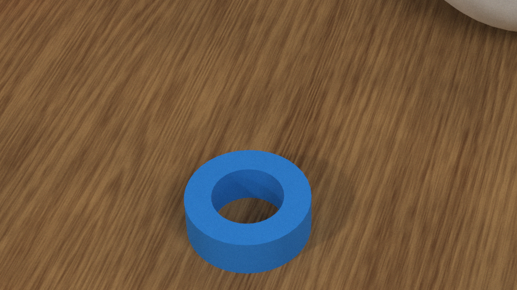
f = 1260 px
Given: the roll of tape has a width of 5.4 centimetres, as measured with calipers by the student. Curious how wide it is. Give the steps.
Actual size = 5.4 cm (from the question)
So the width is 5.4 cm.
